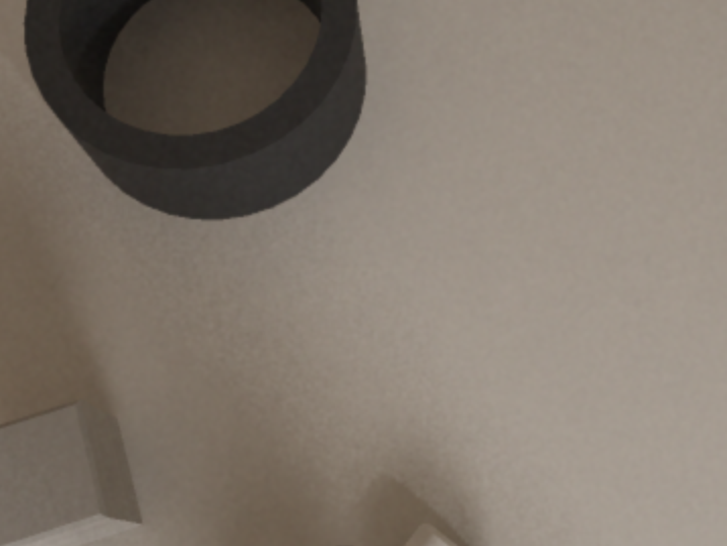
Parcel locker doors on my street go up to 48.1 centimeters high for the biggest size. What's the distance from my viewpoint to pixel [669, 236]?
~36.1 centimeters
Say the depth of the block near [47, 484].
~31.2 centimeters
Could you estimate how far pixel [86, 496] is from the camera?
~31.1 centimeters
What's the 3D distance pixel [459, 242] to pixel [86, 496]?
~13.2 centimeters
